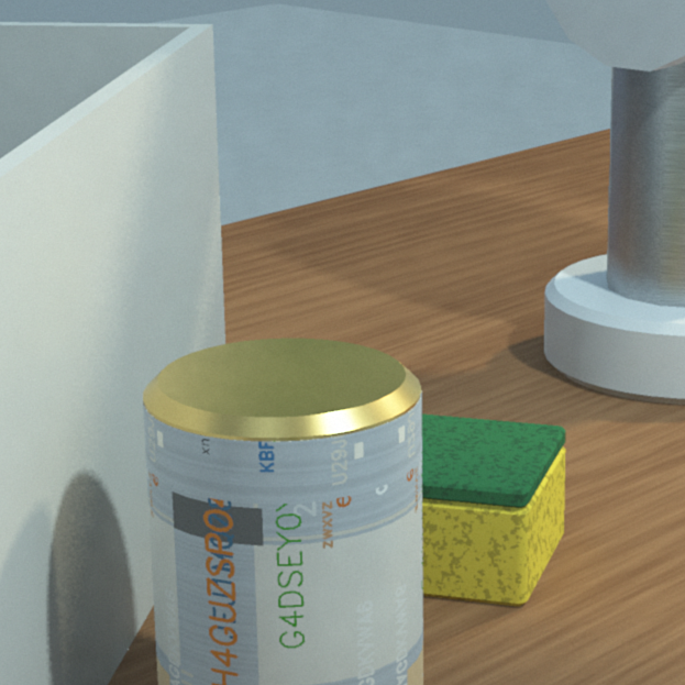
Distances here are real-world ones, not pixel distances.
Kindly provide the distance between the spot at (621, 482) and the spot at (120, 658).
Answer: 22.4 cm
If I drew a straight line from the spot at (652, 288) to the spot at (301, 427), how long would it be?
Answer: 37.8 cm
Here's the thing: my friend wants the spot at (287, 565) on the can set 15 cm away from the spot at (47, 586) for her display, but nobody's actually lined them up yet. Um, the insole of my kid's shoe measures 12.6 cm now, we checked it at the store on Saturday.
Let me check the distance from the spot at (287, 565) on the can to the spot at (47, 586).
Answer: 7.3 cm
